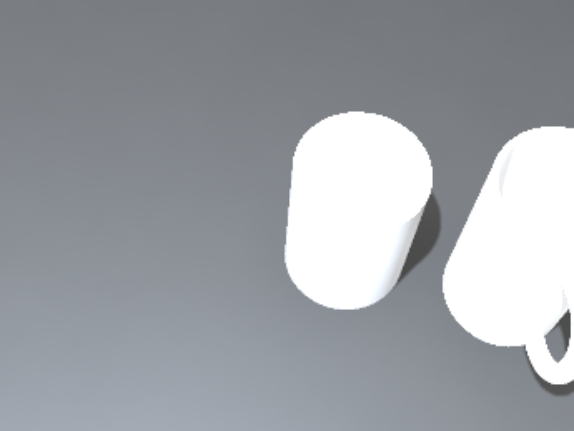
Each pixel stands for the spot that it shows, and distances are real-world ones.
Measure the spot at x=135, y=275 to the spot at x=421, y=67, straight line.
Around 21.2 cm.
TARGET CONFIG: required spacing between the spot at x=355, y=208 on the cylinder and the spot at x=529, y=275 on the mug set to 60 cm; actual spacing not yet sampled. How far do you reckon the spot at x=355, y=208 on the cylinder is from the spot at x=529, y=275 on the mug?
Around 8.1 cm.
